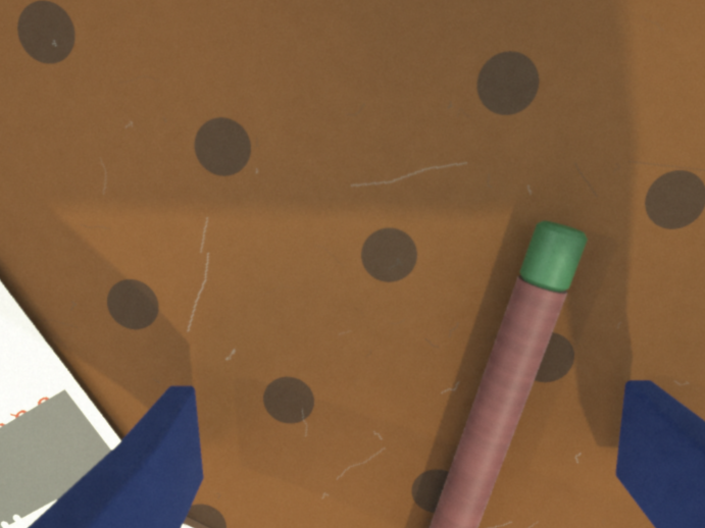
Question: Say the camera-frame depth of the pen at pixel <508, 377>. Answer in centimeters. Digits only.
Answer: 11.4

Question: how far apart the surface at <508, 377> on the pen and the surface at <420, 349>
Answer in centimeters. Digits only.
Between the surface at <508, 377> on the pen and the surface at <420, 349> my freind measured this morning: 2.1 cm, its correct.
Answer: 2.1

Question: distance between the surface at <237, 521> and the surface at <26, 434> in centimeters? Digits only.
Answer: 5.6

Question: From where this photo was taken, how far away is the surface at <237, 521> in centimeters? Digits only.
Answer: 13.9

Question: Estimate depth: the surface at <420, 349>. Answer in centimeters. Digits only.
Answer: 12.5

